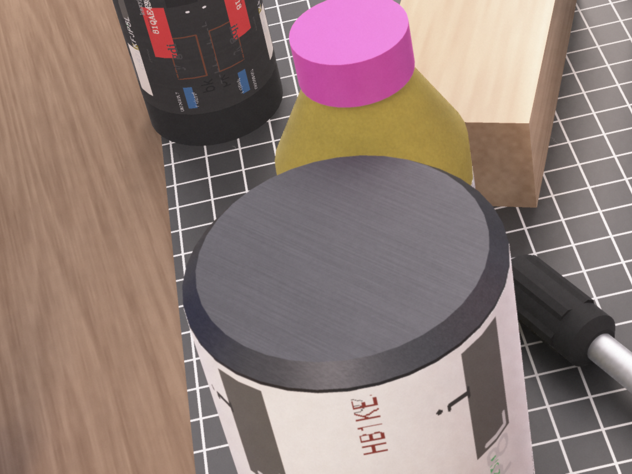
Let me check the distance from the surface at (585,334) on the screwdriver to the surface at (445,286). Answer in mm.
121 millimeters
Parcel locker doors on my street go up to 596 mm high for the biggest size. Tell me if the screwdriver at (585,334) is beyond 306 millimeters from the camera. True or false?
true
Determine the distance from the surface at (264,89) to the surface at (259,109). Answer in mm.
8 millimeters
